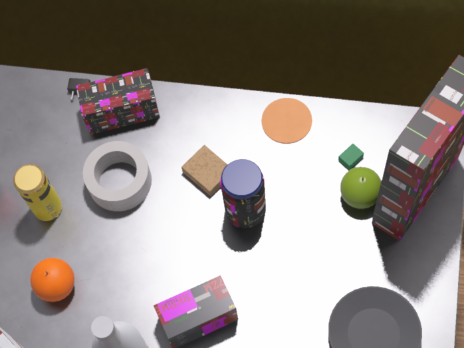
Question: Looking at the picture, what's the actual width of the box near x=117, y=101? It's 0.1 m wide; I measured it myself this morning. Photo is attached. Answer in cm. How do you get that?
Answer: Actual span = 10.0 cm (as stated)
No estimate is needed, so the answer is 10.0 cm.
